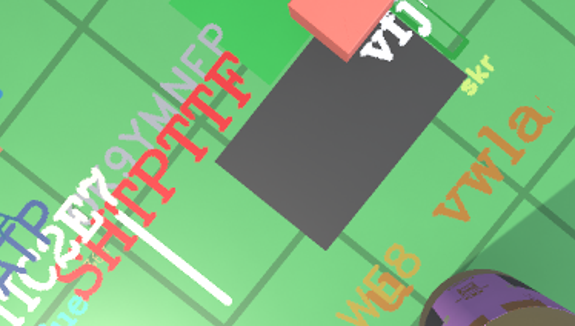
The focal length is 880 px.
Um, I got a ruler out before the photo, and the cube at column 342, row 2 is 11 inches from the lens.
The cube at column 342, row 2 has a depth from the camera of 11 inches.
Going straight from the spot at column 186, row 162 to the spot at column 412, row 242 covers 3 inches.
